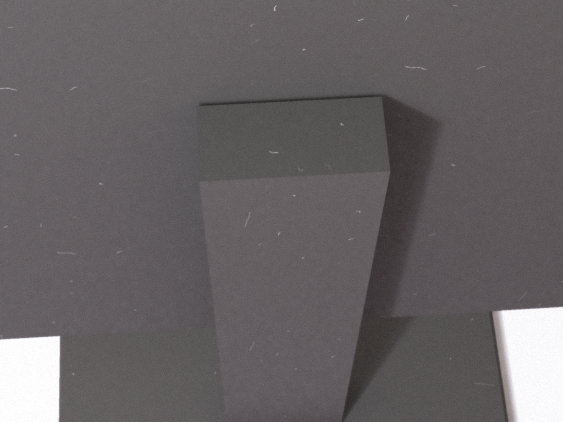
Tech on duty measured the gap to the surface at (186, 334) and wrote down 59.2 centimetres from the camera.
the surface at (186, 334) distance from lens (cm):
59.2
